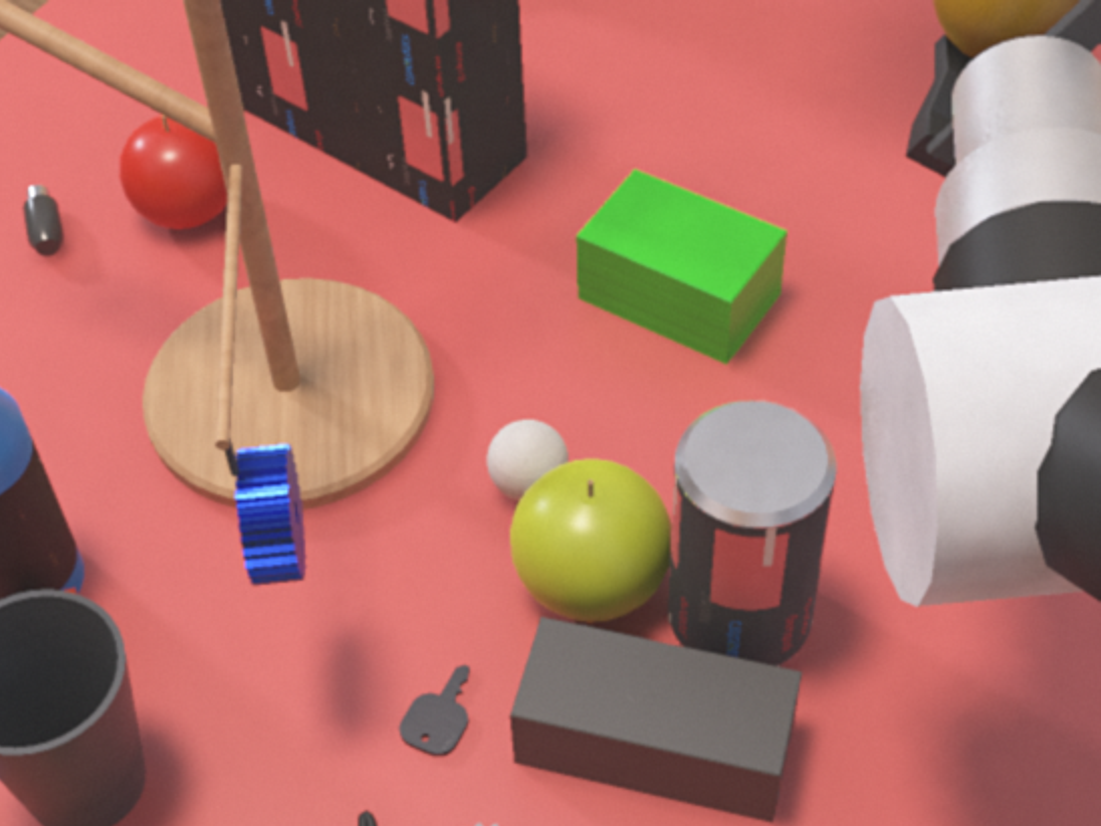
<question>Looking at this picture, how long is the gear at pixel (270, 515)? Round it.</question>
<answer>5 cm.</answer>
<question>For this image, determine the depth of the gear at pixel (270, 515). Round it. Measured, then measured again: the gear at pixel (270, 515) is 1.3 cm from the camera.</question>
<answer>That 1.3 cm doesn't fit this picture. I'd estimate 70 cm.</answer>
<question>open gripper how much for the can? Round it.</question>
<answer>6 cm.</answer>
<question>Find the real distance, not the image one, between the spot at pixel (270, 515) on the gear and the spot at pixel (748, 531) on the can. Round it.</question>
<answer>19 cm.</answer>
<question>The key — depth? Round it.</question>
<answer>81 cm.</answer>
